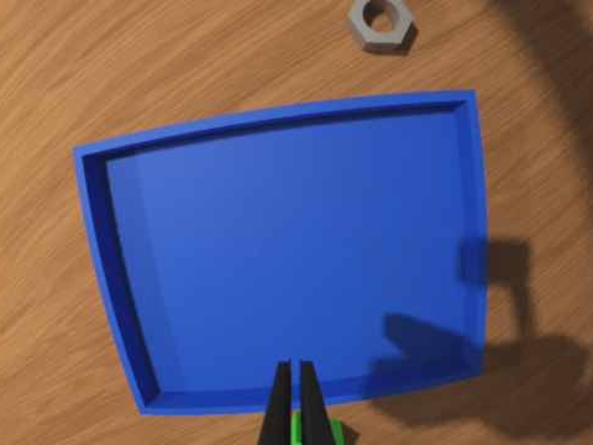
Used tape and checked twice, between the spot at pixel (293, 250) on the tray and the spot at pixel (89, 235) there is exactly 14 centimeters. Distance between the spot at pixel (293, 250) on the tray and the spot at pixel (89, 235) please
14 centimeters.
